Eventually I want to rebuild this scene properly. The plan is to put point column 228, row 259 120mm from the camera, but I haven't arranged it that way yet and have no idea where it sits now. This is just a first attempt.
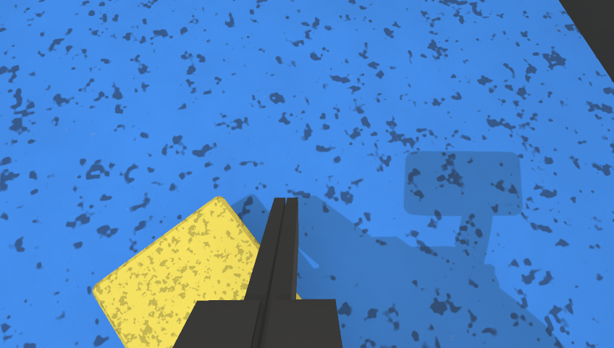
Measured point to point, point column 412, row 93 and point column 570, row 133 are 105mm apart.
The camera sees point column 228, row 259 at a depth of 142mm.
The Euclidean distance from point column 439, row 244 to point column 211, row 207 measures 126mm.
